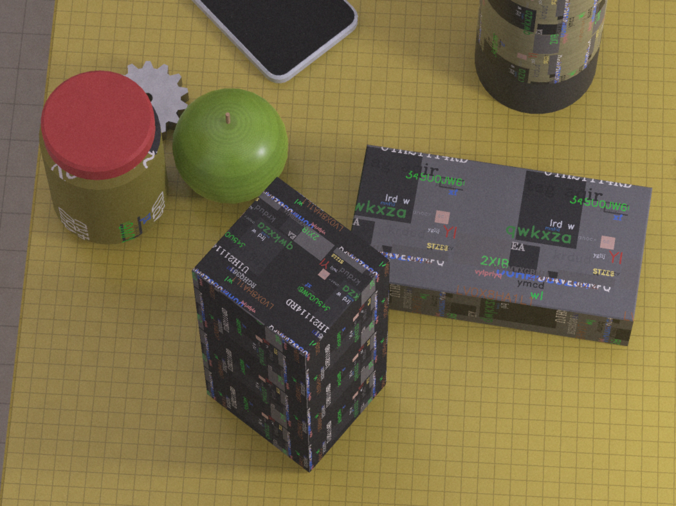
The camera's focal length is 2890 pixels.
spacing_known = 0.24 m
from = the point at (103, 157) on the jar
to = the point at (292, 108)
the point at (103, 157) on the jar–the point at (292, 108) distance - 0.24 m
